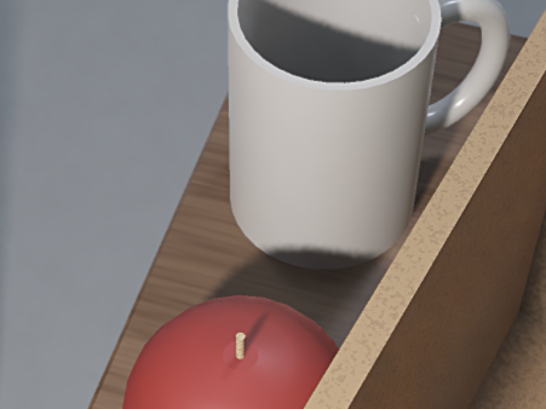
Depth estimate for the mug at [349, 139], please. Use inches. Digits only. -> 18.6
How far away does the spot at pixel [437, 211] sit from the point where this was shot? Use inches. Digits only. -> 13
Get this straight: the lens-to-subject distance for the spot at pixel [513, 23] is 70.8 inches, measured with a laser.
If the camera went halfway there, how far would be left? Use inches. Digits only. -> 35.4
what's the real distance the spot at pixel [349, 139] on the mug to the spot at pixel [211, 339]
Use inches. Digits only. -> 3.3
